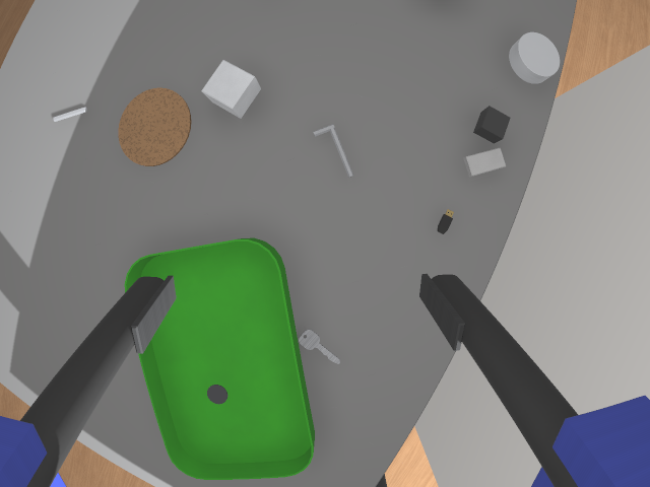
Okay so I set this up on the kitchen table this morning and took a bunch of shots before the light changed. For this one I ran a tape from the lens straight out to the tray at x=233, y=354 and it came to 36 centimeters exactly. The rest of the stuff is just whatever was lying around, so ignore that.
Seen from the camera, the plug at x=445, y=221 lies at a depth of 34.7 centimeters.
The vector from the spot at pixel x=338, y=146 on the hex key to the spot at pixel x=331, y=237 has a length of 8.3 centimeters.
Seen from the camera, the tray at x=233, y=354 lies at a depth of 36 centimeters.
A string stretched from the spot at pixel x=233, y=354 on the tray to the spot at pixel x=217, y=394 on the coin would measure 4.6 centimeters.
